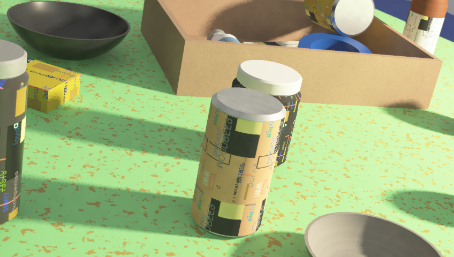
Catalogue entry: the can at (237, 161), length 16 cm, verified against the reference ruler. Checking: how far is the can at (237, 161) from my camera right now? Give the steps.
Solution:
Physical size ~ 16.0 cm (from the question)
Edge pixels: (222, 236), (252, 89)
Apparent size = sqrt((252 - 222)**2 + (236 - 89)**2) = 150 px
Focal length ~ 720 px
Depth = focal length * physical size / apparent size = 720 * 16.0 / 150 = 76.8 cm
